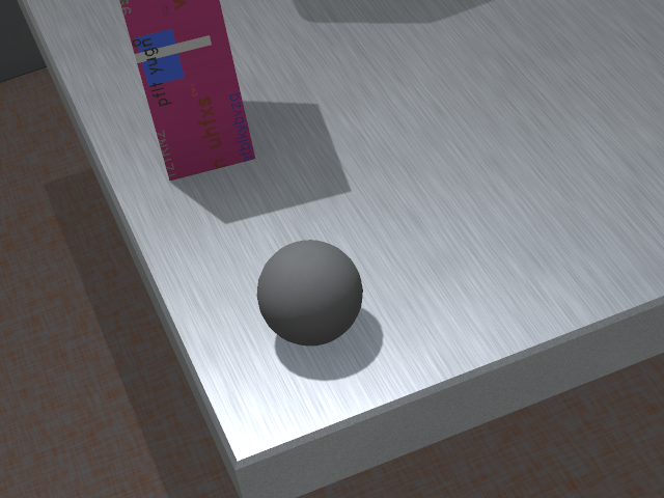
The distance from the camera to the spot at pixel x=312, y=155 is 69.2 cm.
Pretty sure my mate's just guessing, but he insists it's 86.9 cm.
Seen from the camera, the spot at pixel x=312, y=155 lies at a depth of 69.2 cm.
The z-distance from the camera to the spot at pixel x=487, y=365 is 58.3 cm.
